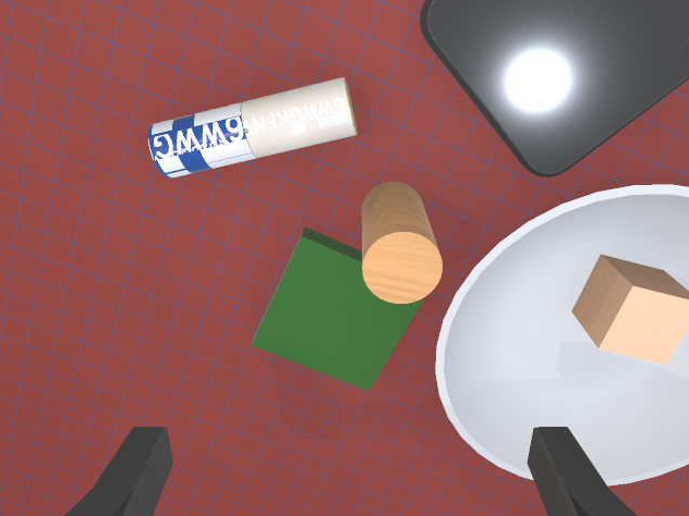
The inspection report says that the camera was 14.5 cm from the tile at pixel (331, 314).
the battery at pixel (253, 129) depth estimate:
11.9 cm
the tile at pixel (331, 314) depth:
14.5 cm
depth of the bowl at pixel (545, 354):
15.4 cm
